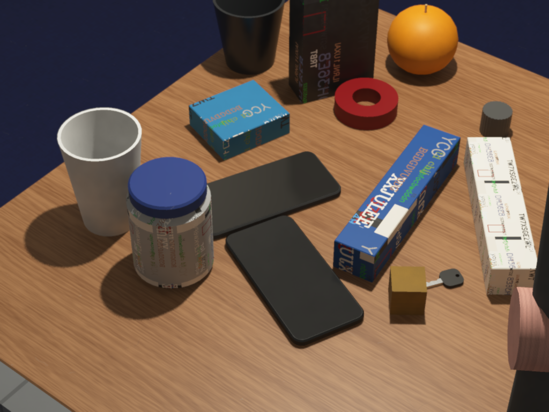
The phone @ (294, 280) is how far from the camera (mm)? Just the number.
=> 1082
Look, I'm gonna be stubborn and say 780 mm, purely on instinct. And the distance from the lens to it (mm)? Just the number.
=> 1082
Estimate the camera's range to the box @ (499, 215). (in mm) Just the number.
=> 1107
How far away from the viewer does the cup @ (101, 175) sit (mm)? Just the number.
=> 1069
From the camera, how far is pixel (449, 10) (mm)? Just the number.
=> 2910
